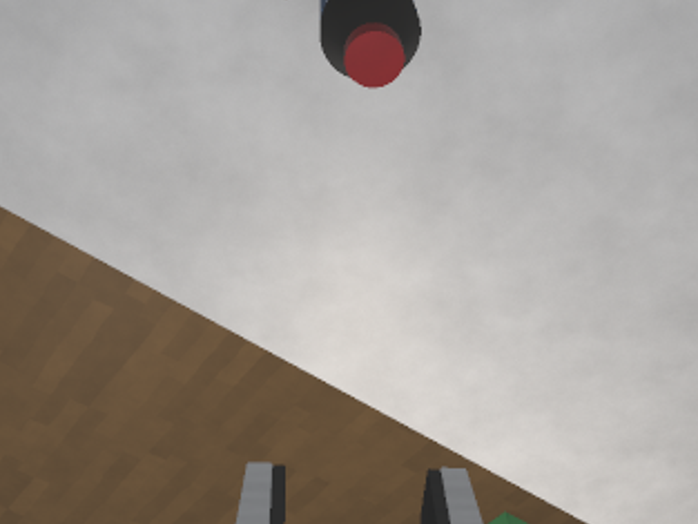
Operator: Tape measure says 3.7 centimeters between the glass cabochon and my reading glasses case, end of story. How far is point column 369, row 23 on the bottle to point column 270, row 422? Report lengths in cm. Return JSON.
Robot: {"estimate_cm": 151.8}
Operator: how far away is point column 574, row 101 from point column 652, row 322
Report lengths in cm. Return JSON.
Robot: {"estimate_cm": 22.4}
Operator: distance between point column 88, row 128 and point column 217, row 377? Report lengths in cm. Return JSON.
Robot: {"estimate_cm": 123.5}
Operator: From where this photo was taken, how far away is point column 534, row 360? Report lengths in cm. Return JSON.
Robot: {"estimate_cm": 66.3}
